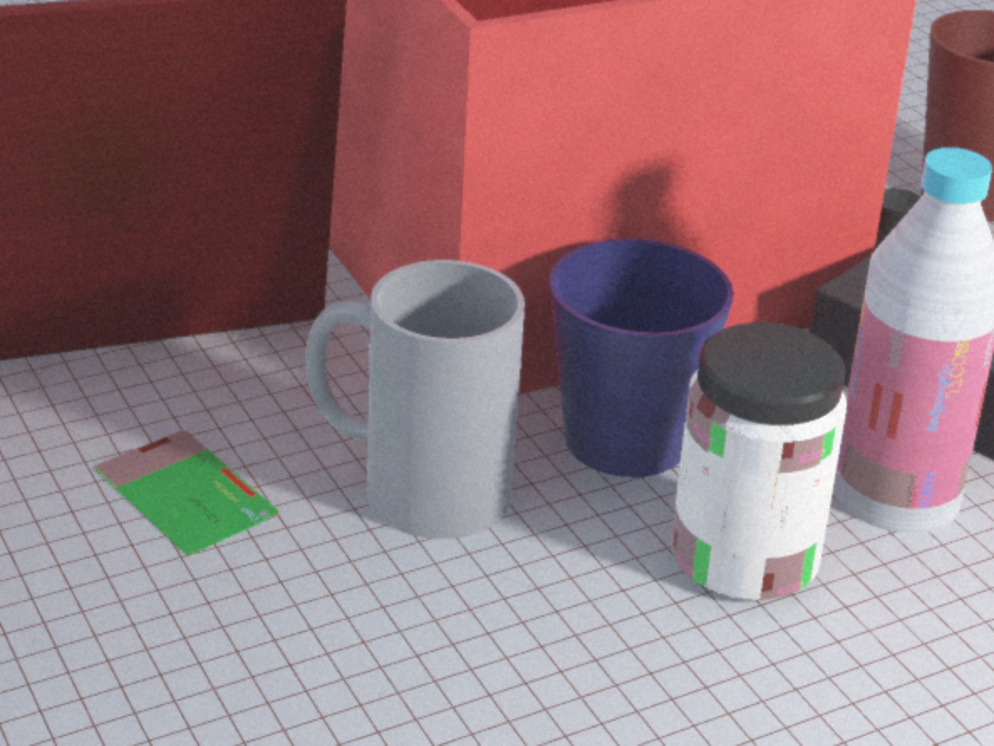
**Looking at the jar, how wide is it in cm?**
6.9 centimetres

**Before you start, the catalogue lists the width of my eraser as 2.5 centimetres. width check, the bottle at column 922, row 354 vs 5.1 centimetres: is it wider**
yep

